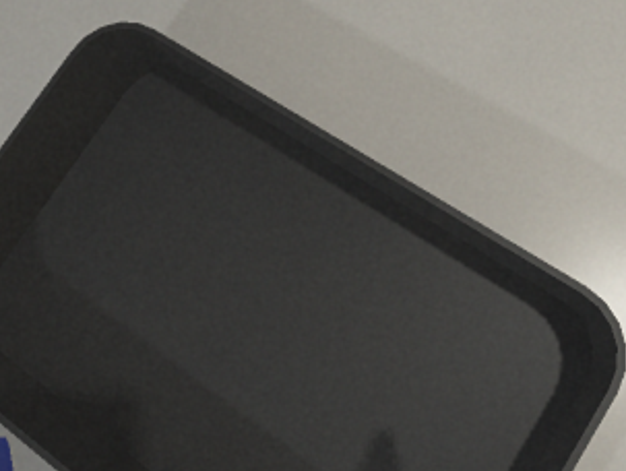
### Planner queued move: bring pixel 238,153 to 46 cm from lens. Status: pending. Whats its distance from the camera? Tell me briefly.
The depth at pixel 238,153 is 30.4 cm.

